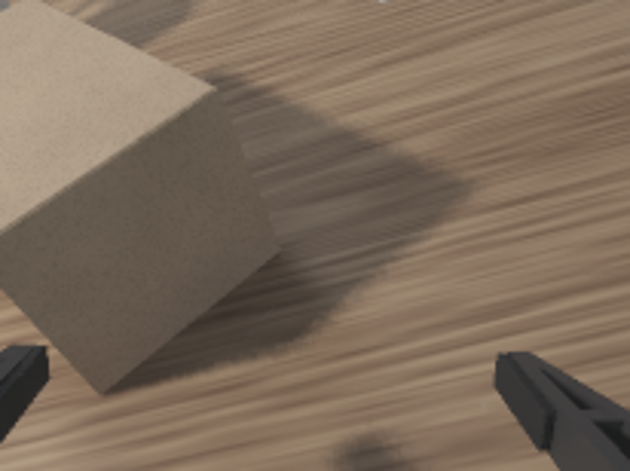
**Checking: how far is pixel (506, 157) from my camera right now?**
Pixel (506, 157) sits 8.9 inches from the camera.

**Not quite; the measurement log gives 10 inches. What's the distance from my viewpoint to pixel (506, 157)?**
The depth of pixel (506, 157) is 10 inches.

